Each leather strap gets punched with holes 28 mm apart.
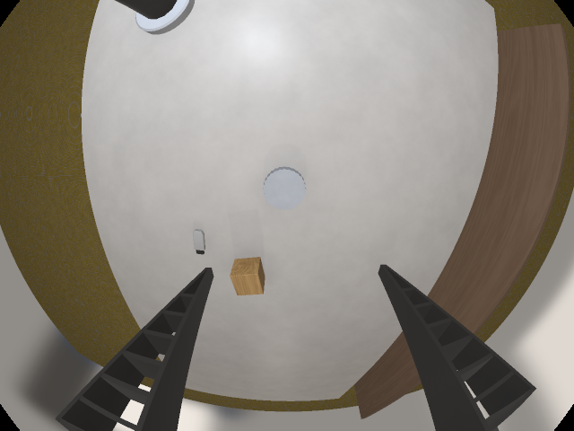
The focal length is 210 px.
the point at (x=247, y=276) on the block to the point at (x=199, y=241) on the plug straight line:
95 mm
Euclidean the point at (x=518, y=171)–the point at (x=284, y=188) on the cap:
485 mm
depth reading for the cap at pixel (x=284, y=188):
277 mm
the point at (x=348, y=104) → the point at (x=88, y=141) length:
427 mm
